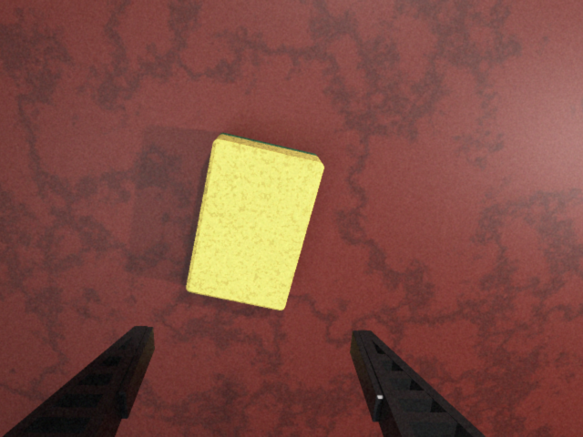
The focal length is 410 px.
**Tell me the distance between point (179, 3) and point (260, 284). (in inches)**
about 6 inches

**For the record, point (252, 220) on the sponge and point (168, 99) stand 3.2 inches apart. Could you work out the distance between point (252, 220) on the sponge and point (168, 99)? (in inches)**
3.2 inches

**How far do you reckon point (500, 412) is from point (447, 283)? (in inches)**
about 4.6 inches

